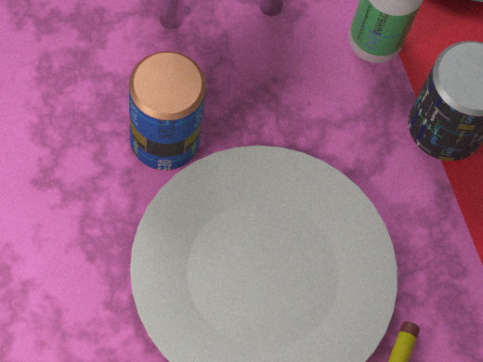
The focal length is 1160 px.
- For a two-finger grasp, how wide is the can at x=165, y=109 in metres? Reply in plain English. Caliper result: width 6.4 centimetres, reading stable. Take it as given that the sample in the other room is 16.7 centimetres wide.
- You said it's 0.064m.
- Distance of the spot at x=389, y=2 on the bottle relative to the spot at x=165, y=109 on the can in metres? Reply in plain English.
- I get 0.232m.
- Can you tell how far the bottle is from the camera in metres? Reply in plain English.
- 1.042m from the camera.
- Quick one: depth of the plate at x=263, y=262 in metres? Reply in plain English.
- The camera is 1.053m from the plate at x=263, y=262.
